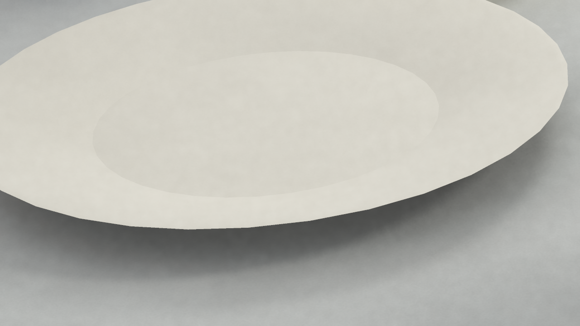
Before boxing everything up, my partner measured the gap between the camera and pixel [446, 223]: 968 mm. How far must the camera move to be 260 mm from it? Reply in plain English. It works out to 708 mm.
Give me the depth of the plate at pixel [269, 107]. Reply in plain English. The camera is 1103 mm from the plate at pixel [269, 107].
